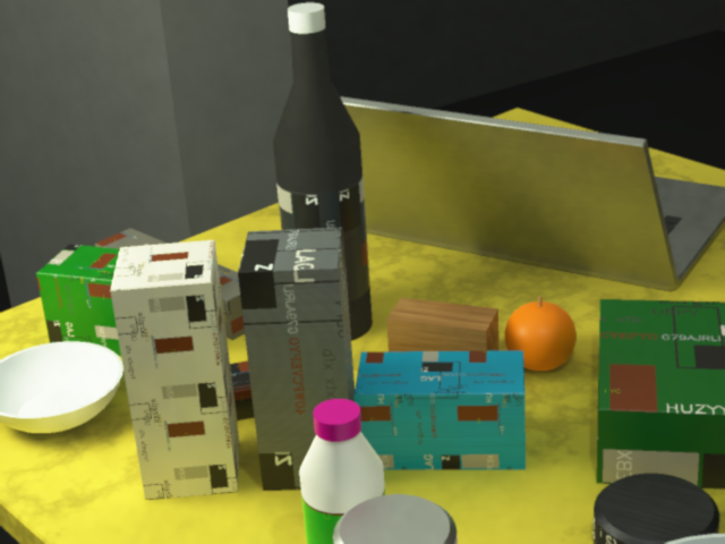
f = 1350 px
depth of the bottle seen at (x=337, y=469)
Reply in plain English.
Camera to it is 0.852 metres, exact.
Depth: 0.852 metres.
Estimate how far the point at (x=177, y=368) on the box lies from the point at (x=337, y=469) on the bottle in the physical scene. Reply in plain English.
Straight line: 0.183 metres.
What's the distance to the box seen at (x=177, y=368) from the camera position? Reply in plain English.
That's 0.98 metres.
